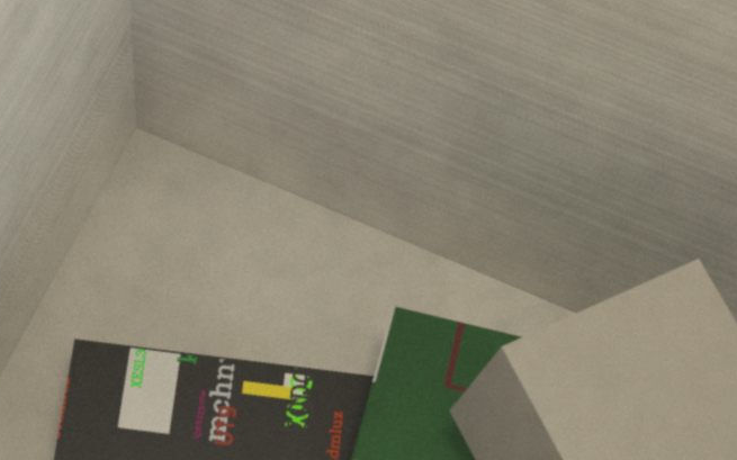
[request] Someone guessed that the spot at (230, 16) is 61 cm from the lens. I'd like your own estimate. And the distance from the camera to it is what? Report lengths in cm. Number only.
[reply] 55.6
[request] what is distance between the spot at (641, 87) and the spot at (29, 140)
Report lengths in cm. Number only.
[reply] 17.3
